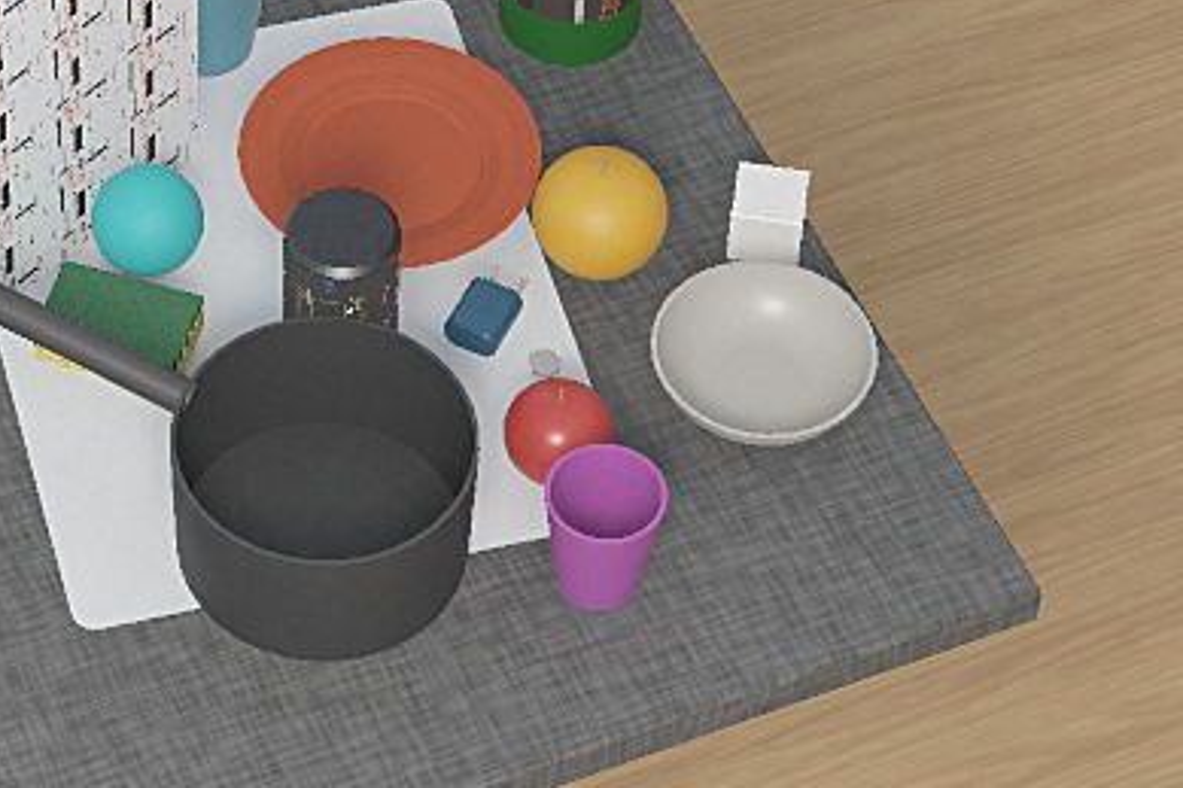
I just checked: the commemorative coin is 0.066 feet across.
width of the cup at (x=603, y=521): 0.2 feet
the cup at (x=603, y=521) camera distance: 8.7 feet
